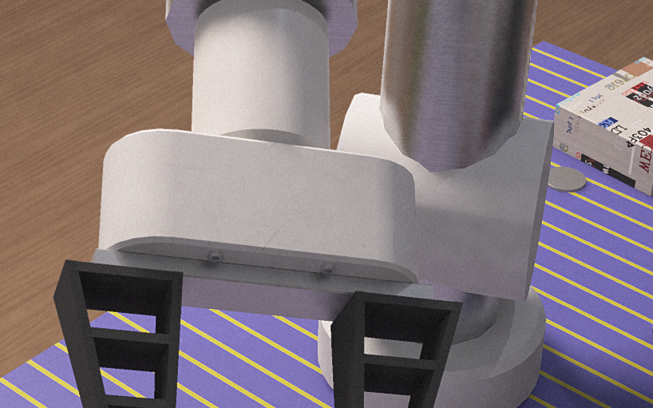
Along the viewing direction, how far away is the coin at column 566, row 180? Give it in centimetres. 92 centimetres or so.
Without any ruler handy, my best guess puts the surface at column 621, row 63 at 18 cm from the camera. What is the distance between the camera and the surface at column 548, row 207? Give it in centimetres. I'd estimate 90 centimetres.
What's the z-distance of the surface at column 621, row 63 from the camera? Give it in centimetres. Somewhere near 251.7 centimetres.
